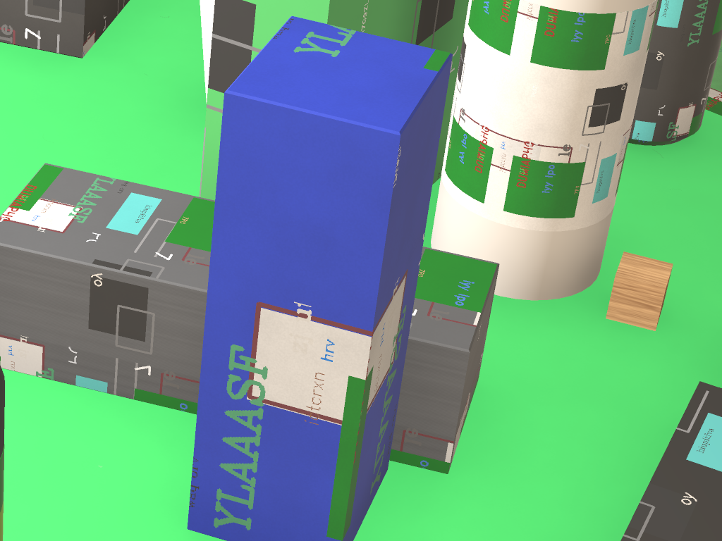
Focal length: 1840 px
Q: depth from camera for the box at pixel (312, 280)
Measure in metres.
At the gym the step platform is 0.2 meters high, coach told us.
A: I'd estimate 0.656 meters.
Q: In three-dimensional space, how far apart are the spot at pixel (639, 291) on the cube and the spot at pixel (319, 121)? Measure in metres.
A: It comes to 0.31 meters.
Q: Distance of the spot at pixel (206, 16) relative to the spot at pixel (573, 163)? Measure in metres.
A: Roughly 0.243 meters.
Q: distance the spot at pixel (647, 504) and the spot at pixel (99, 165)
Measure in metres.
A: ~0.372 meters
